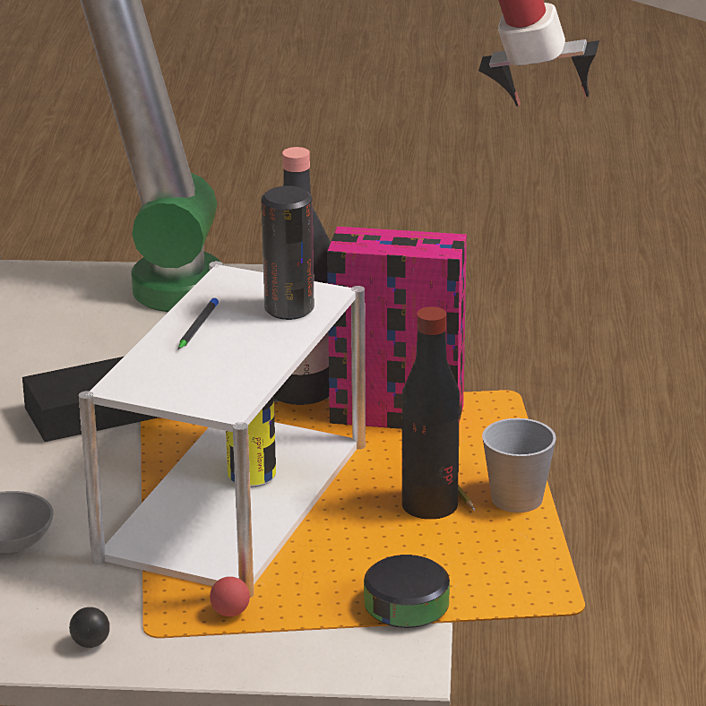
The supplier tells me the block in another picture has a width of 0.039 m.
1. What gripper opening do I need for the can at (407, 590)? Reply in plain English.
0.08 m, roughly.
